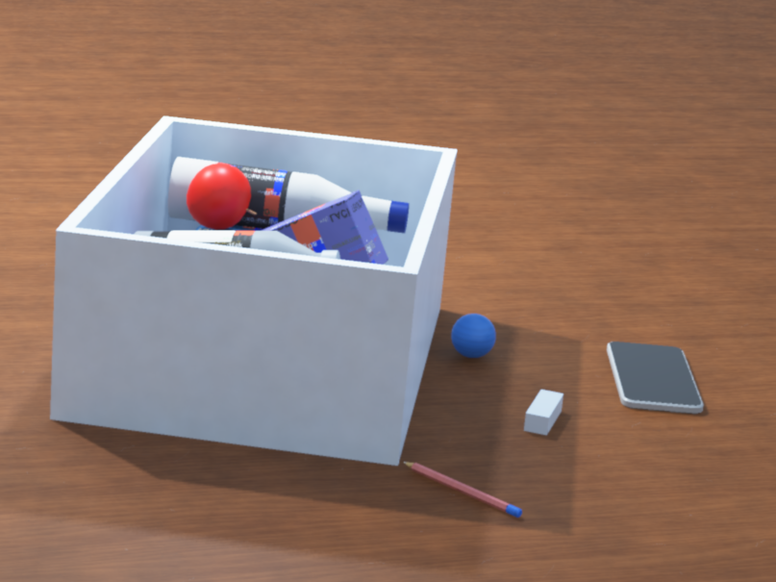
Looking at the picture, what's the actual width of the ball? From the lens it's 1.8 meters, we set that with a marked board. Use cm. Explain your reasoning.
Depth ~ 180.0 cm (given)
Endpoints: (451, 335), (495, 335)
Size in the image = 495 - 451 = 44 px
Focal length ~ 1920 px
Actual size = depth * size in the image / focal length = 180.0 * 44 / 1920 = 4.1 cm
